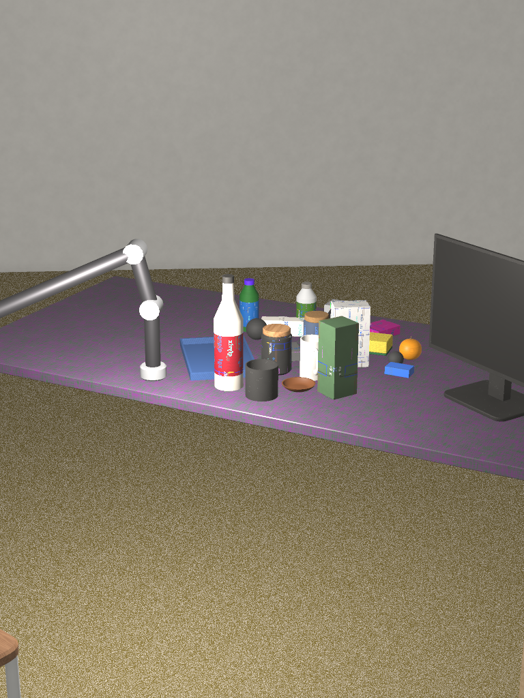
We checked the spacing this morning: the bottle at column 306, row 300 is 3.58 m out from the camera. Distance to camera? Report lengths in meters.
3.58 m
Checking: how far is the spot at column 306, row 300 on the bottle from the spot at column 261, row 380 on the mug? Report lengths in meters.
roughly 0.58 m
